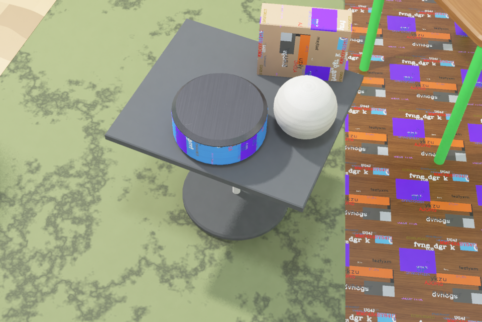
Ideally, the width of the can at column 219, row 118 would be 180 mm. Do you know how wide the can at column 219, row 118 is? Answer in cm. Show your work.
Depth ≈ 64.6 cm
Endpoints: (172, 119), (266, 119)
Size in the image = 266 - 172 = 94 px
Focal length ≈ 740 px
Actual size = depth · size in the image / focal length = 64.6 · 94 / 740 = 8.2 cm
